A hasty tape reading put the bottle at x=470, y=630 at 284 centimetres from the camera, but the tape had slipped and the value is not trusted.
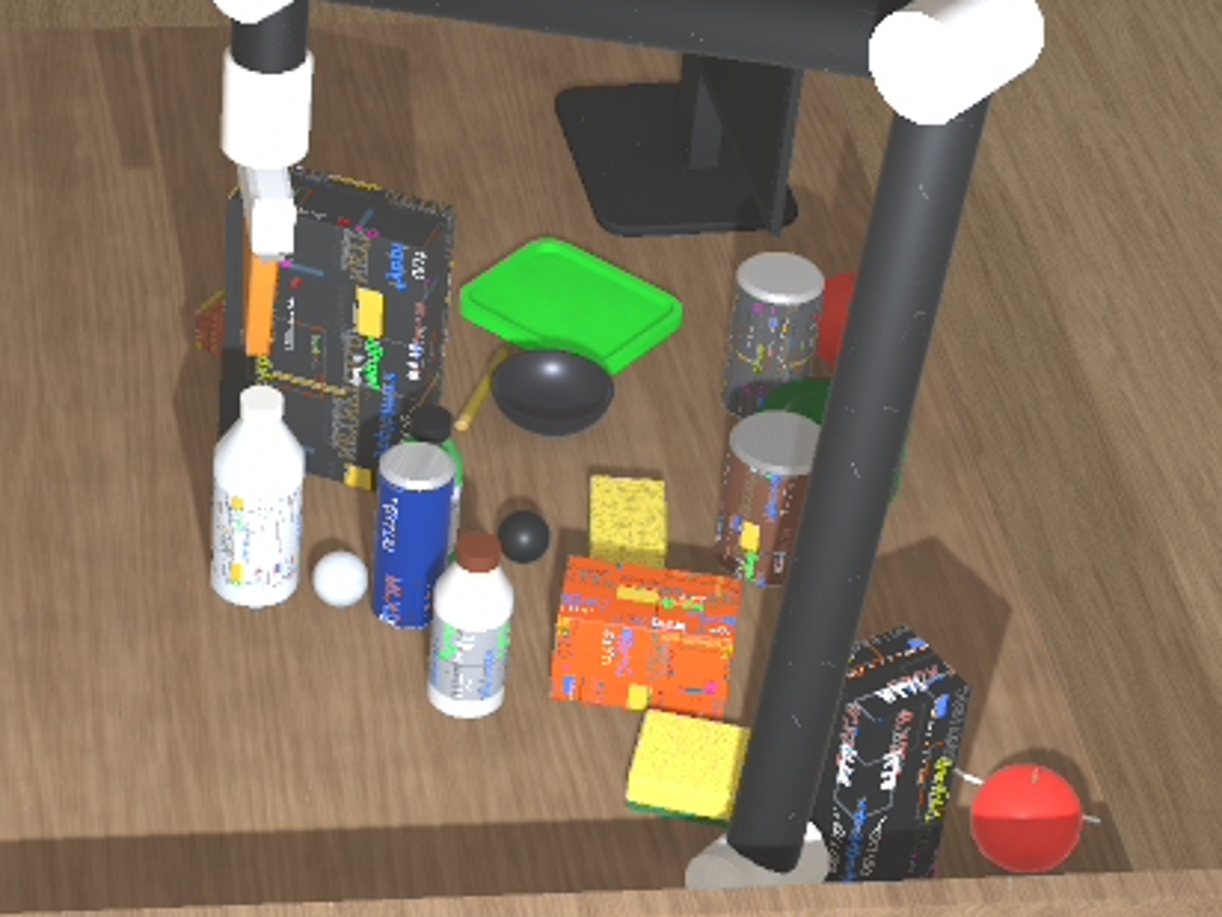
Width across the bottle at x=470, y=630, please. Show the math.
Depth ≈ 256.5 cm
Endpoints: (435, 621), (509, 627)
Apparent span = √((509 − 435)² + (627 − 621)²) = 74 px
Focal length ≈ 3760 px
Actual span = depth × apparent span / focal length = 256.5 × 74 / 3760 = 5.0 cm
